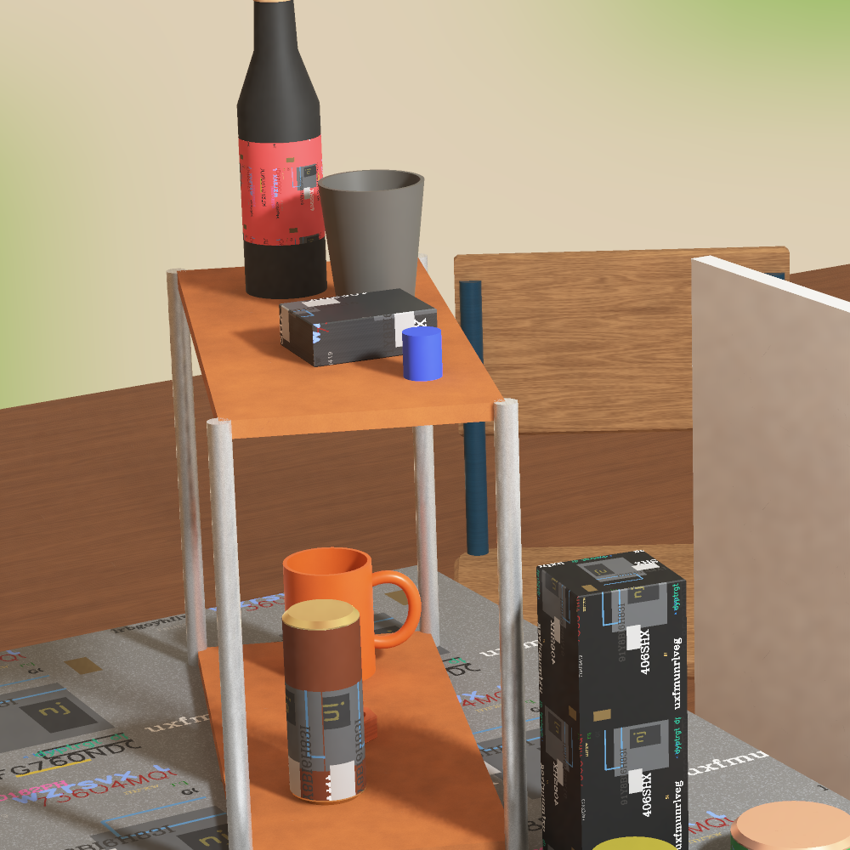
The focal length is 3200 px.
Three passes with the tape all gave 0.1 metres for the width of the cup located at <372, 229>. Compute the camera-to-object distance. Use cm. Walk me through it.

Actual span = 10.0 cm (your figure)
Opposite edges: (325, 232), (419, 232)
Span in pixels = 419 - 325 = 94 px
Depth = focal length · actual span / span in pixels = 3200 · 10.0 / 94 = 340.4 cm
